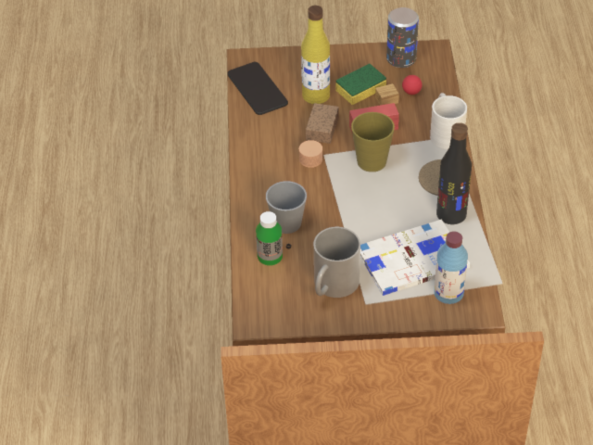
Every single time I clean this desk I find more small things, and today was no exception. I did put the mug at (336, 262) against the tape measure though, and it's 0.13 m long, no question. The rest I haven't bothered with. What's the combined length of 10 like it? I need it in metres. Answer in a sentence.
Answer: That would be 1.3 m.
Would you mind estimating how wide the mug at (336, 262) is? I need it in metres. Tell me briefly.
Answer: 0.08 m
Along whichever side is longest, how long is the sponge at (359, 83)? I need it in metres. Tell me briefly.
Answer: 0.1 m.
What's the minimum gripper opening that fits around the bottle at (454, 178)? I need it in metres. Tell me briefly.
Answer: 0.06 m
